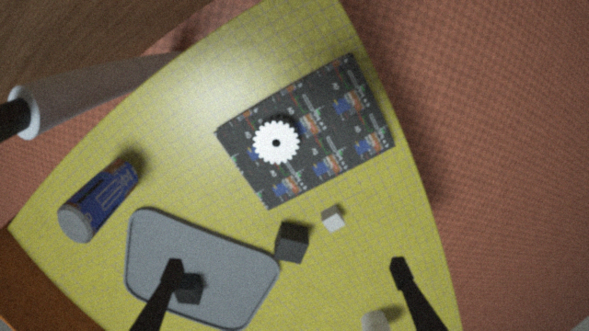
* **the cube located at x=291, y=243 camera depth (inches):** 14.7
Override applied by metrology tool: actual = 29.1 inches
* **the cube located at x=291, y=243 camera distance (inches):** 29.1
